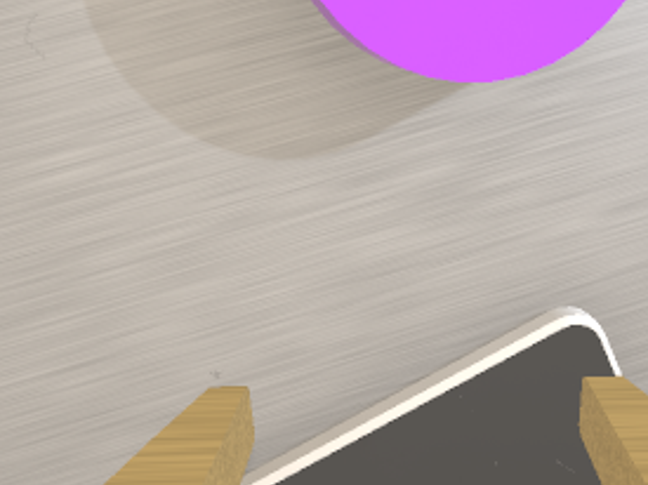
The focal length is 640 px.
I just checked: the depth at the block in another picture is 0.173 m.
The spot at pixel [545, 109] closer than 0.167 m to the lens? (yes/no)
Yes.
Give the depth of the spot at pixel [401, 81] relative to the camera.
Maybe 0.137 m.
